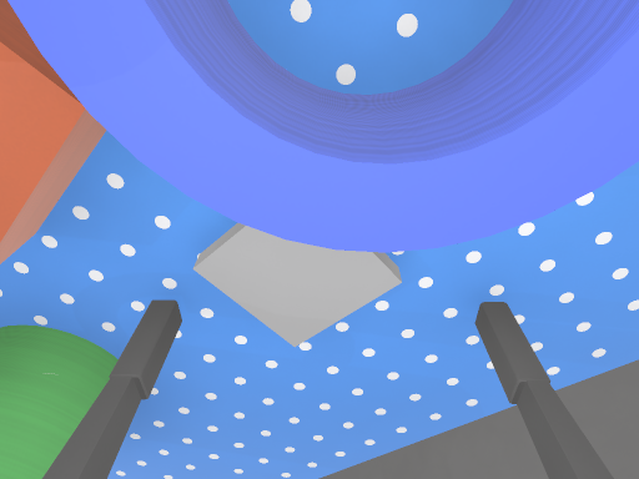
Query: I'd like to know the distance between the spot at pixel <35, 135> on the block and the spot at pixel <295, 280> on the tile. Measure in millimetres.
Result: approx. 80 millimeters
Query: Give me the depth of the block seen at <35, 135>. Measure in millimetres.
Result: approx. 85 millimeters
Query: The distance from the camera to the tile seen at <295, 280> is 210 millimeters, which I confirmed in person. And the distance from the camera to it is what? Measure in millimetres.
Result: 210 millimeters
